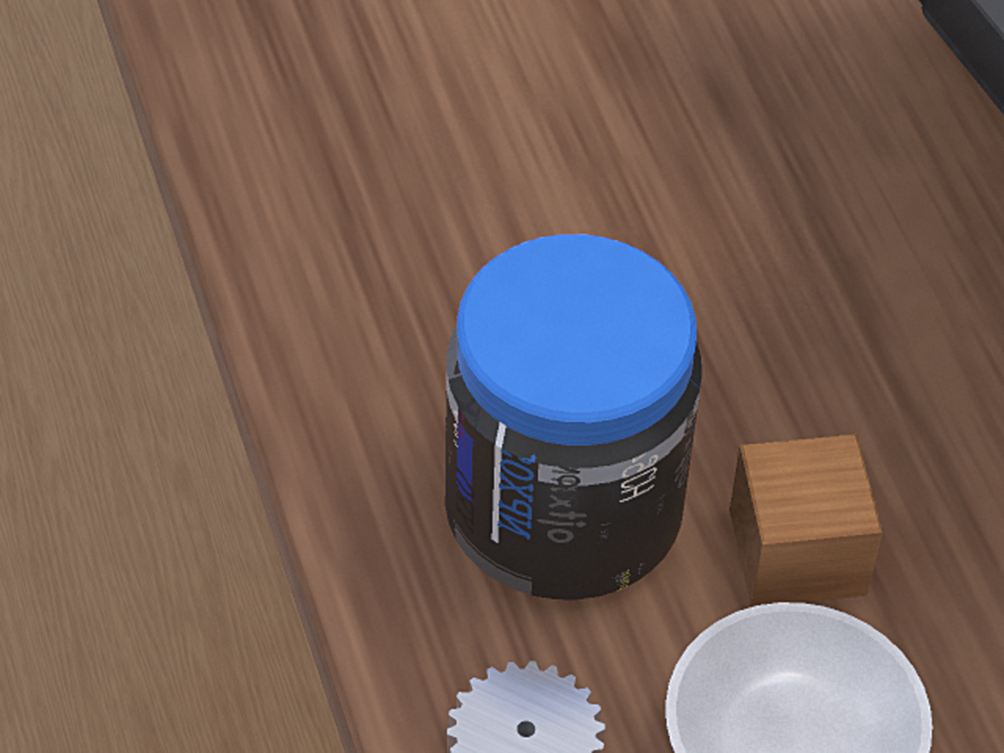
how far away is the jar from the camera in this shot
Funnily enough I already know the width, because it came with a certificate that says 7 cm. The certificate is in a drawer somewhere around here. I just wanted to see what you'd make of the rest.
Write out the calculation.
Real span = 7.0 cm (as stated)
Opposite edges: (446, 416), (695, 416)
Span in the image = 695 - 446 = 249 px
Focal length ≈ 2690 px
Distance = focal length · real span / span in the image = 2690 · 7.0 / 249 = 75.6 cm
